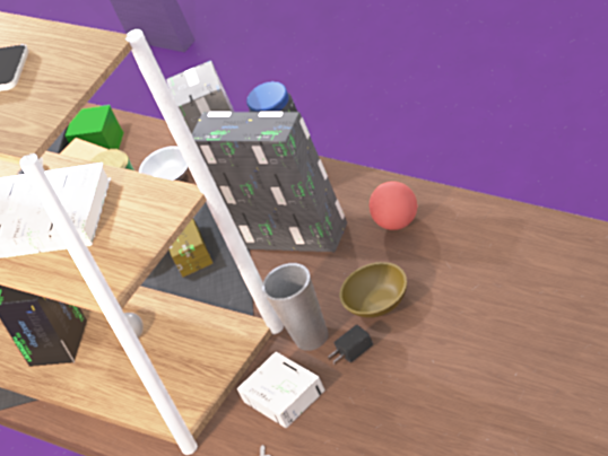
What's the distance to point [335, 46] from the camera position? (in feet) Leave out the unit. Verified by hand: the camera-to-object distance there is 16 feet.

16

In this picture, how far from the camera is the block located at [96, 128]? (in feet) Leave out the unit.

11.4

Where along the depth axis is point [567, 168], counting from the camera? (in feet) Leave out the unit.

14.2

